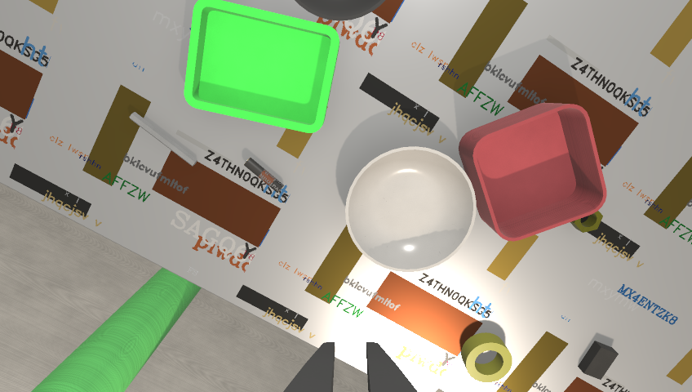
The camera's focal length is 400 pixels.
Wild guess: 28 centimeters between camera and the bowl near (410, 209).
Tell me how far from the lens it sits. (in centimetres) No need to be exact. 41 centimeters
